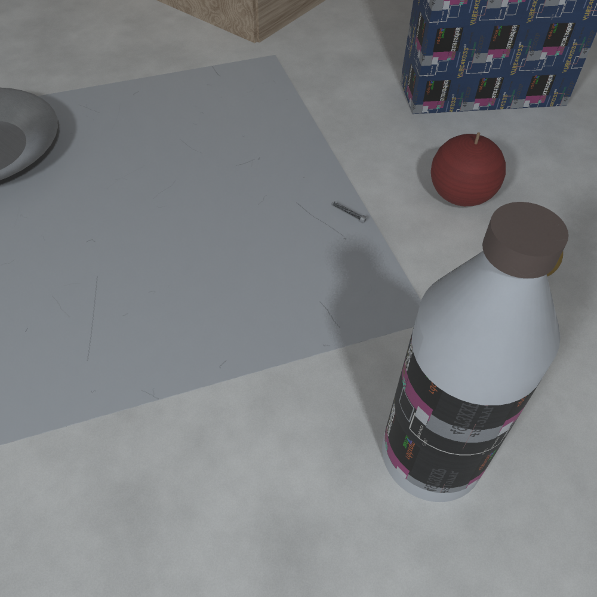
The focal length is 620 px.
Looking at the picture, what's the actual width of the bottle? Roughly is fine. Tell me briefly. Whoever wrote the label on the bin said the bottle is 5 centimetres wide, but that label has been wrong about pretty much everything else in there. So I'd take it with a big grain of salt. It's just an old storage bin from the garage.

Around 6 centimetres, I'd say.

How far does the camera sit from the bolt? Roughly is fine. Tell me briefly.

Close to 54 centimetres.

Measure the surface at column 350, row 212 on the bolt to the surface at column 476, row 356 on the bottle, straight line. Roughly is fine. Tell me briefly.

It comes to 29 centimetres.

